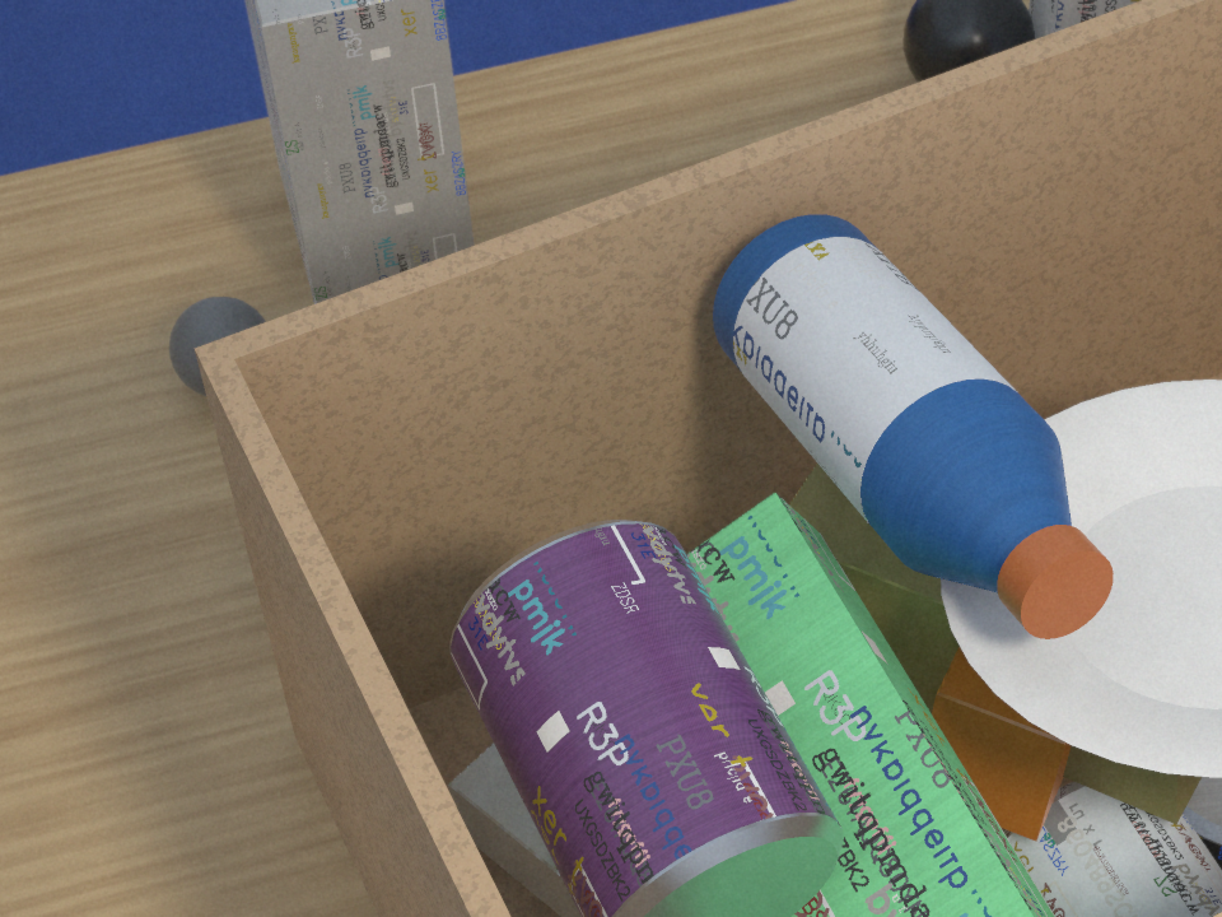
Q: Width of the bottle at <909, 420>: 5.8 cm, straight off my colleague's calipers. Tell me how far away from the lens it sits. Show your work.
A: Real size = 5.8 cm (as stated)
Opposite edges: (849, 498), (990, 364)
Size in the image = √((990 − 849)² + (498 − 364)²) = 195 px
Focal length ≈ 2730 px
Depth = focal length × real size / size in the image = 2730 × 5.8 / 195 = 81.2 cm
